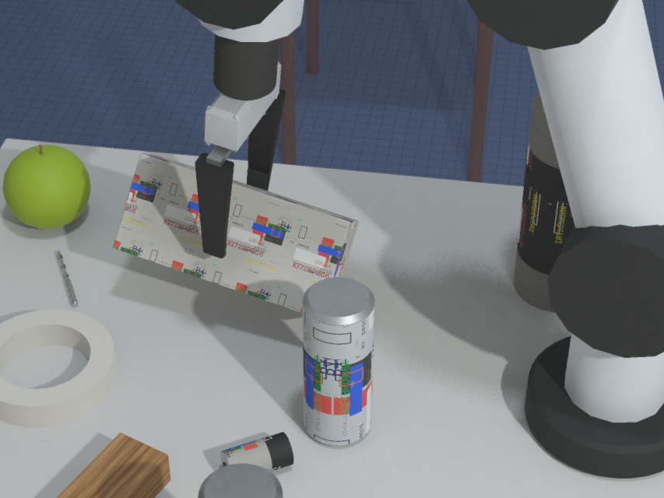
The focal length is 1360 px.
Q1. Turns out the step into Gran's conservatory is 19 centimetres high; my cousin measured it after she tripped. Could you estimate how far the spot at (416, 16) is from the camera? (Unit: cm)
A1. approximately 330.5 centimetres

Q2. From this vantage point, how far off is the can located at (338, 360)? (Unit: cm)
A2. approximately 99.7 centimetres

